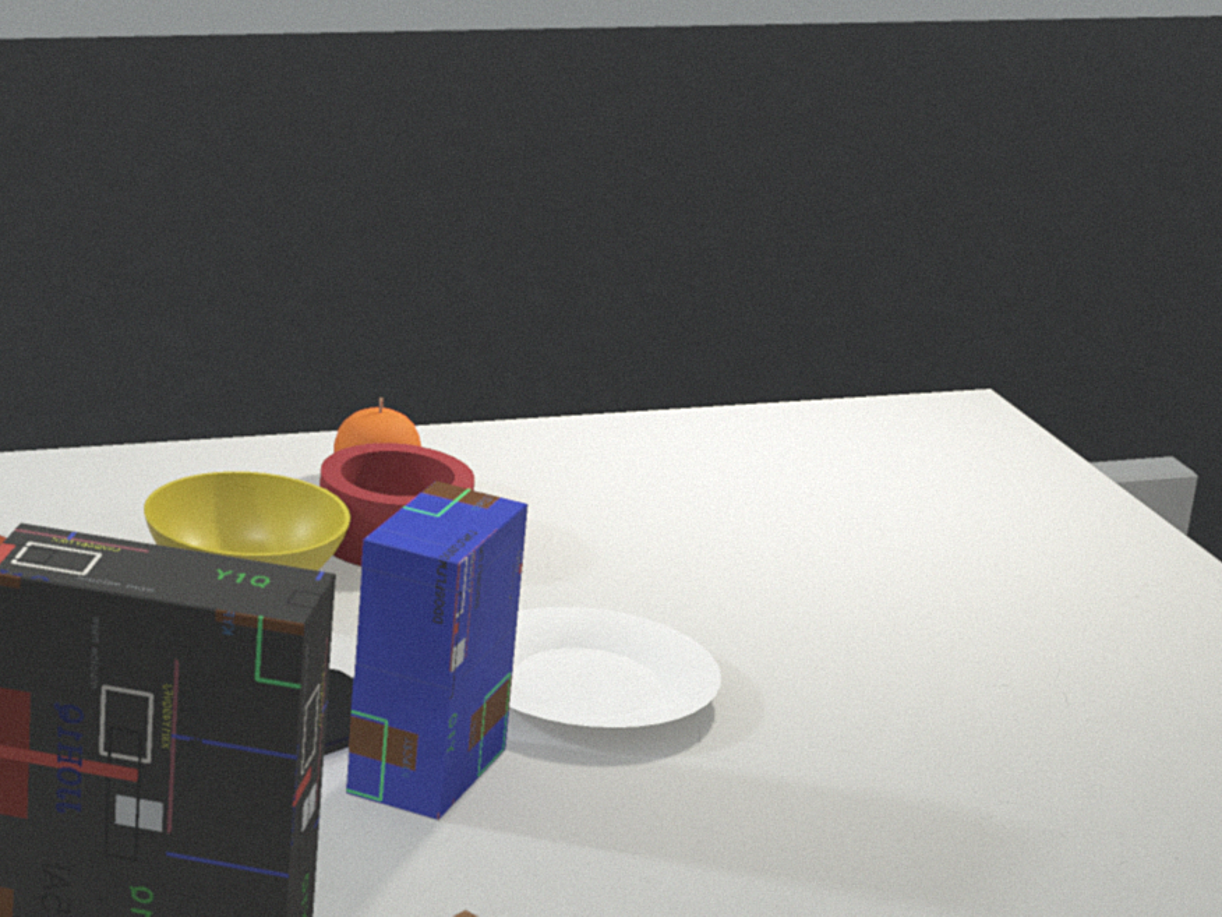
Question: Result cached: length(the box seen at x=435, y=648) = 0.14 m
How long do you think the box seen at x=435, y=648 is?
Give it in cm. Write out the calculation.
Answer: True span ≈ 14.0 cm (your figure)
There's nothing to calculate: the length is 14.0 cm.
